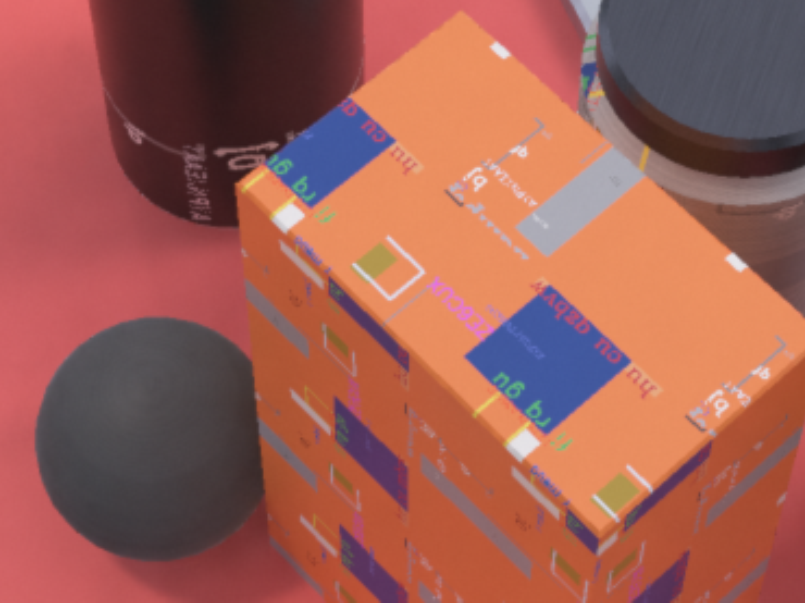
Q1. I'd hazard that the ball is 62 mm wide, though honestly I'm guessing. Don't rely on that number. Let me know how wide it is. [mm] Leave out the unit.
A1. 51

